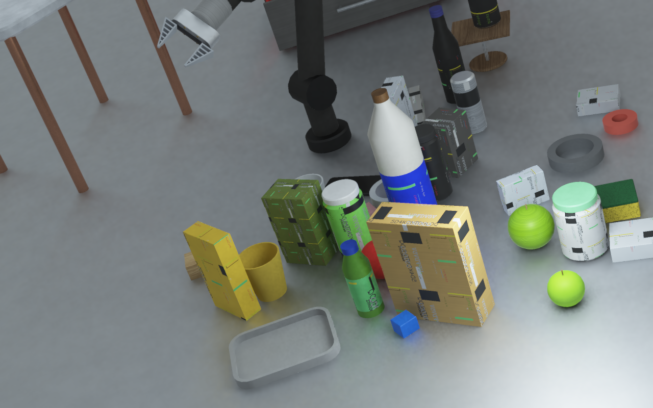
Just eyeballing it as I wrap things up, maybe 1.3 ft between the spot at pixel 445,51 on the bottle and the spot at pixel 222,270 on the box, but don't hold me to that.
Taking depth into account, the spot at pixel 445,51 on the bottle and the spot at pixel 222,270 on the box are 2.6 ft apart.
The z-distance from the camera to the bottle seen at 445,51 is 8.1 ft.
